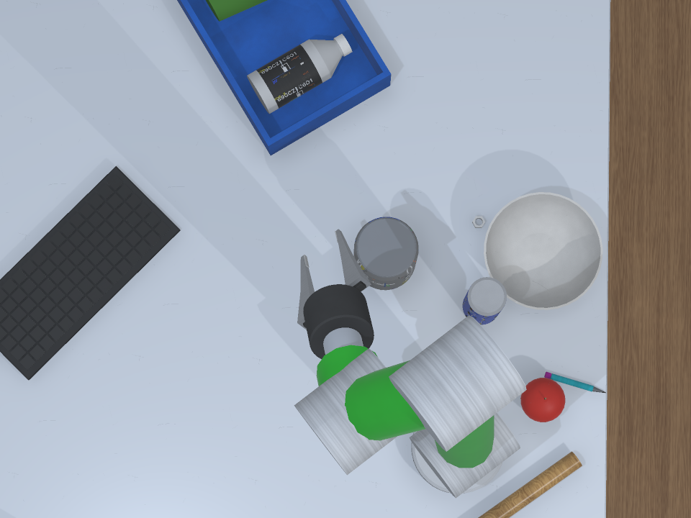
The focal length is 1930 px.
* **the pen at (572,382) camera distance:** 2.7 m
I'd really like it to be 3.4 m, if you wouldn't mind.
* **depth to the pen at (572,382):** 2.7 m
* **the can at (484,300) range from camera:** 2.6 m
